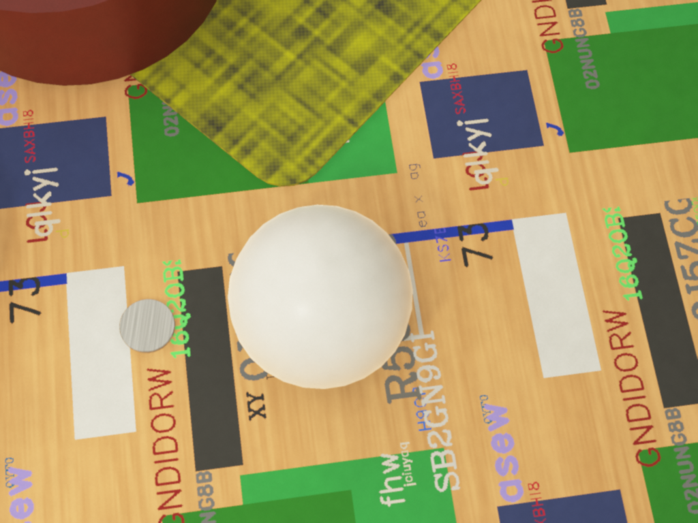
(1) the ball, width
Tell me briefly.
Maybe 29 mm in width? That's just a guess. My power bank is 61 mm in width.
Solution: Roughly 56 mm.
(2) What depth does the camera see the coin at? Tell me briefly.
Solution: 366 mm.
